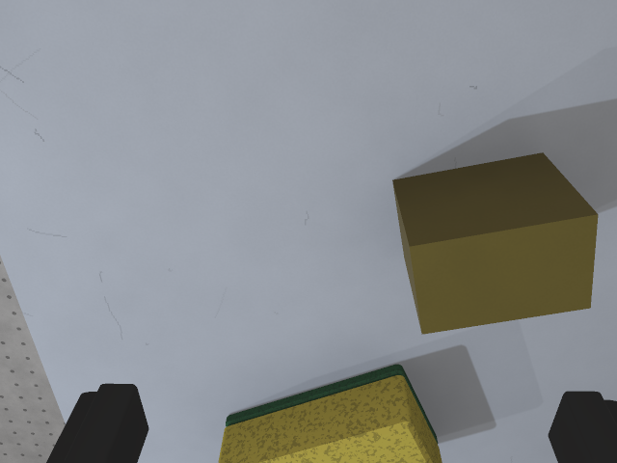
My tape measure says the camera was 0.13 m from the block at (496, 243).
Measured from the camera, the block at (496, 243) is 0.13 m away.
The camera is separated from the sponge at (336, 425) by 0.192 m.
